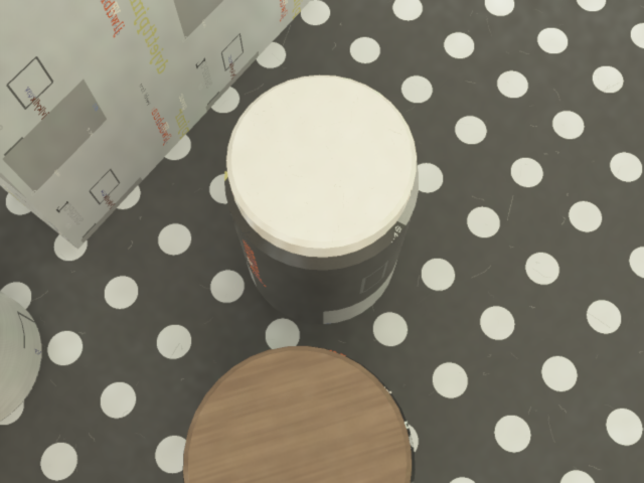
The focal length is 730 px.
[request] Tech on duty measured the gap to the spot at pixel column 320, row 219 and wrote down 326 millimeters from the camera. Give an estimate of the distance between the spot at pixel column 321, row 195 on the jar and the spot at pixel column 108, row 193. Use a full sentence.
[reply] The straight-line distance between the spot at pixel column 321, row 195 on the jar and the spot at pixel column 108, row 193 is 191 millimeters.
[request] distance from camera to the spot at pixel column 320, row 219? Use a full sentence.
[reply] Relative to the camera, the spot at pixel column 320, row 219 sits at a depth of 326 millimeters.
